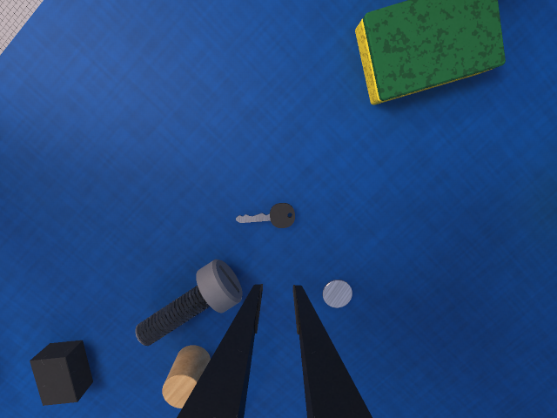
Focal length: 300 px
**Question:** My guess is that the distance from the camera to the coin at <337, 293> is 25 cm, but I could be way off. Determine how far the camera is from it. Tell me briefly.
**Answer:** I'd say 25.2 cm.

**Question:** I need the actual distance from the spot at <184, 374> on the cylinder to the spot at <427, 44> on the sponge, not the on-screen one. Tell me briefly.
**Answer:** Somewhere around 29.1 cm.

